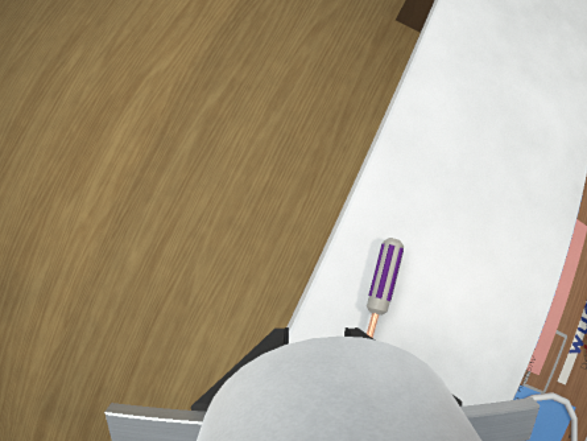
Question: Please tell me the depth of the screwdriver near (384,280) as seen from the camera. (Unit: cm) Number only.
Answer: 25.1

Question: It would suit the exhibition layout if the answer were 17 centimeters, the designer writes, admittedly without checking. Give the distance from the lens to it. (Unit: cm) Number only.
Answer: 25.1

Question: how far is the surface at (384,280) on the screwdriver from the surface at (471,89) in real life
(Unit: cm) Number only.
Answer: 16.8

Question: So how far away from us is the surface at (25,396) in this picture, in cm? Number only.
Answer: 100.8

